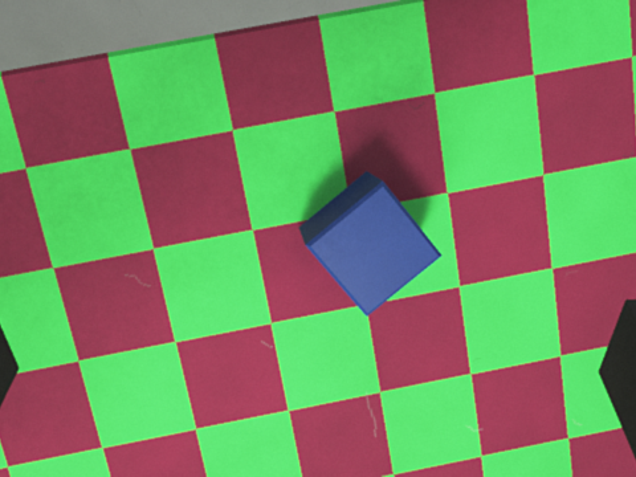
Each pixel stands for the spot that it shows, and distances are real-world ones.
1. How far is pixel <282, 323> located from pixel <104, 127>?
10.3 centimetres.
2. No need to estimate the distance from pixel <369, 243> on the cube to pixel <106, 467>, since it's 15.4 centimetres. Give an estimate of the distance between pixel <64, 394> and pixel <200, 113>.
13.1 centimetres.
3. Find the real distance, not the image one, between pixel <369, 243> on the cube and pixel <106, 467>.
15.4 centimetres.
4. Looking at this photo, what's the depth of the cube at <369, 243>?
23.1 centimetres.
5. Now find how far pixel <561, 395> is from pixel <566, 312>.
3.9 centimetres.
